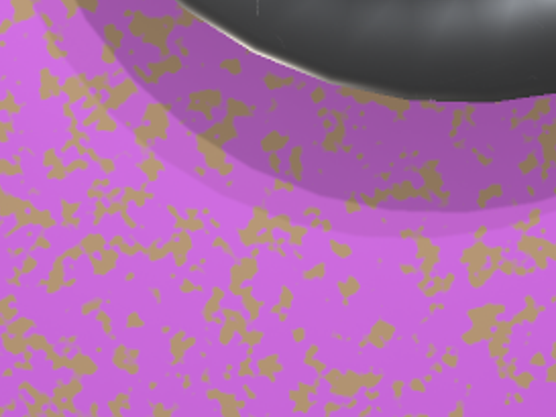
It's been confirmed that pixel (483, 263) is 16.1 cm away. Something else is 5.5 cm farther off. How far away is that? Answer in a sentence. That comes to 21.6 cm.
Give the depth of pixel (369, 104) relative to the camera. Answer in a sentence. Along the camera's viewing axis, pixel (369, 104) is 15.6 cm out.
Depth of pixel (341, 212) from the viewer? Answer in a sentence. Measured from the camera, pixel (341, 212) is 15.8 cm away.
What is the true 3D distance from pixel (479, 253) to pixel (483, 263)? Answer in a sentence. The Euclidean distance from pixel (479, 253) to pixel (483, 263) measures 0.2 cm.
